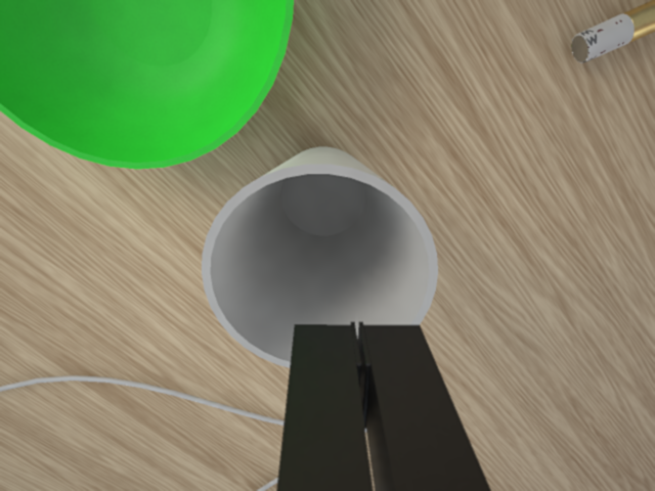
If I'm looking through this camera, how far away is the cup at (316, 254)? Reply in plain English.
The cup at (316, 254) sits 8.3 inches from the camera.
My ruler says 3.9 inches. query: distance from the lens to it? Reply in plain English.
The cup at (316, 254) sits 3.9 inches from the camera.
